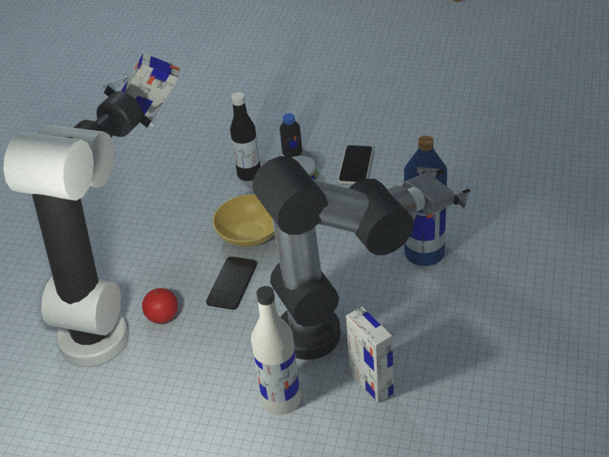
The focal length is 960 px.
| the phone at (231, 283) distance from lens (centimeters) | 208 |
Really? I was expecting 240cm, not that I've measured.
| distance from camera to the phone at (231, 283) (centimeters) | 208 |
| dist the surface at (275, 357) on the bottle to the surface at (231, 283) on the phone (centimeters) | 40 |
